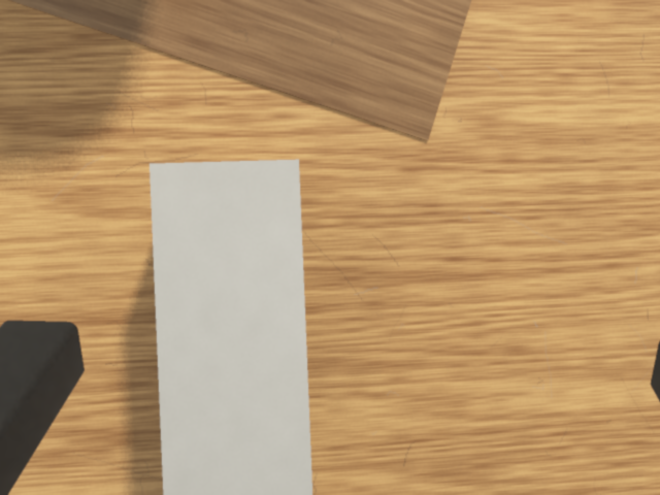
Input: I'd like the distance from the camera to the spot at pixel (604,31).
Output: 245 mm
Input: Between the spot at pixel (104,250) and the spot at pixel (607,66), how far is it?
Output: 169 mm
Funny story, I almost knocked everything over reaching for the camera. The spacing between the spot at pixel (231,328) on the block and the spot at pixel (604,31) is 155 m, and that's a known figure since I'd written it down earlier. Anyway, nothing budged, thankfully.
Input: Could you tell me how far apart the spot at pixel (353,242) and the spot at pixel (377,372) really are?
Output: 41 mm
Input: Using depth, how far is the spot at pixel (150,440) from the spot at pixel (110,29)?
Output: 124 mm
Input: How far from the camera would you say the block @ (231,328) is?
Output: 189 mm
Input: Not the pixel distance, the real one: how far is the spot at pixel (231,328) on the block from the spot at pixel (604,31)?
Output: 155 m can't be right. It looks like about 155 mm.
